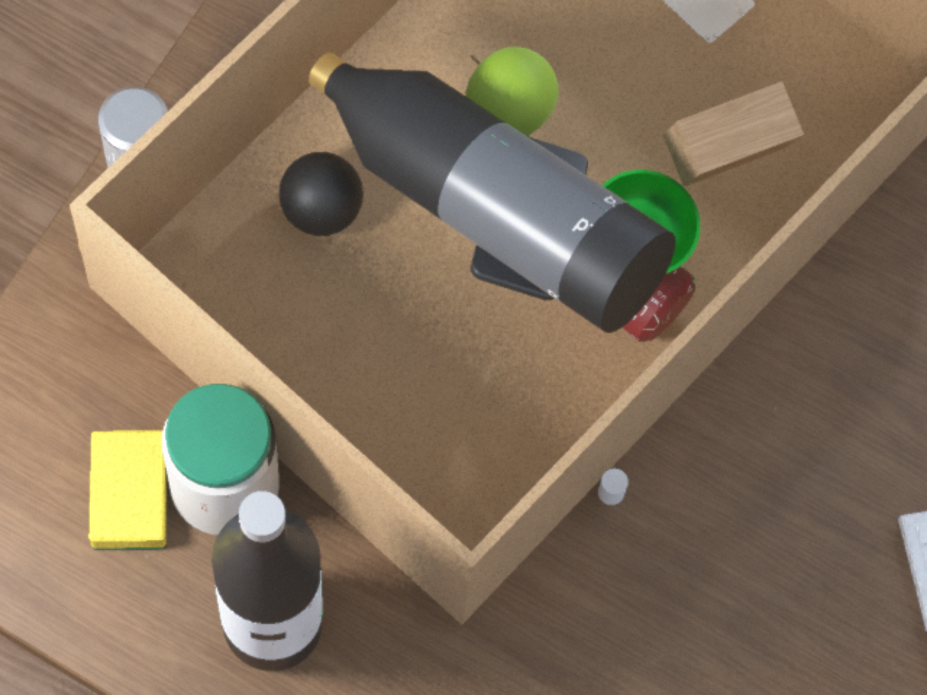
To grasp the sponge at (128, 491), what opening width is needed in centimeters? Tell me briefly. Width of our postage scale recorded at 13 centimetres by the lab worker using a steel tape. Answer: Edge to edge, the sponge at (128, 491) spans 6 centimetres.
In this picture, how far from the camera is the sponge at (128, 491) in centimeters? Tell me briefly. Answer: Seen from the camera, the sponge at (128, 491) lies at a depth of 208 centimetres.
